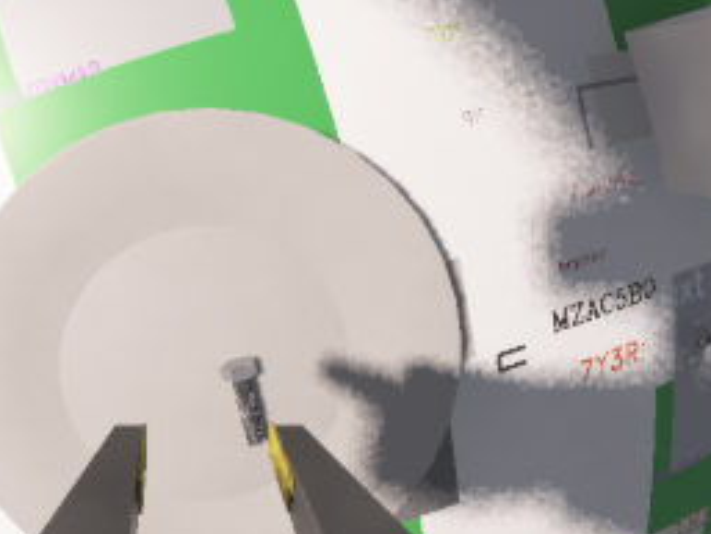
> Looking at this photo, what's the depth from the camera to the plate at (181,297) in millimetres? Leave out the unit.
303
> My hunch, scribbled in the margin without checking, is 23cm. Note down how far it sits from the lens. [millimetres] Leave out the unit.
303
